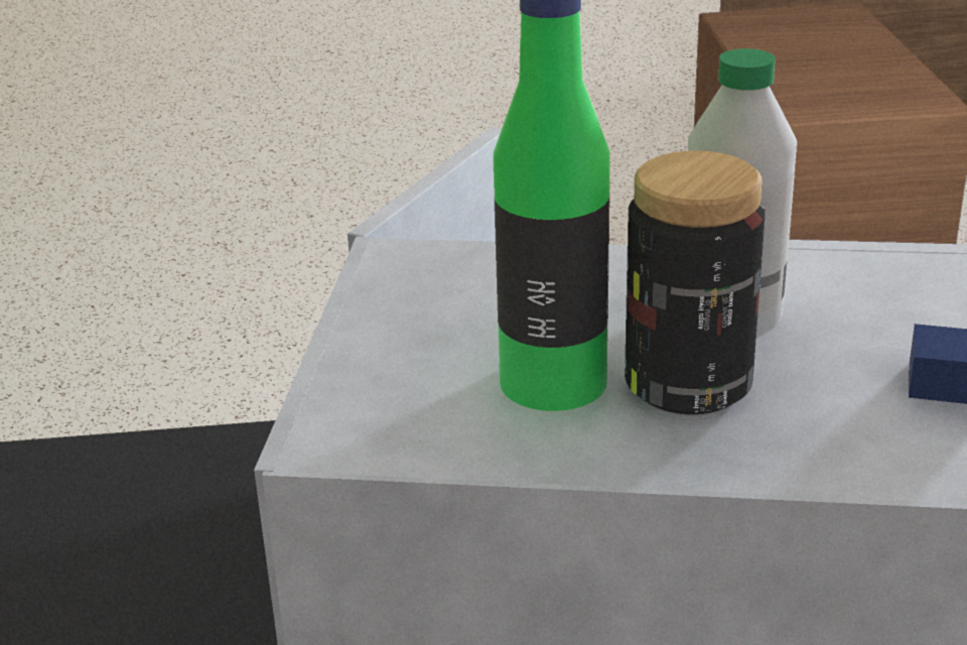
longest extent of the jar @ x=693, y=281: 0.138 meters
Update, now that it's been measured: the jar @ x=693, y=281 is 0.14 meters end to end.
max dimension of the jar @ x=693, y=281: 0.14 meters
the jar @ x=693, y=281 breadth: 0.07 meters
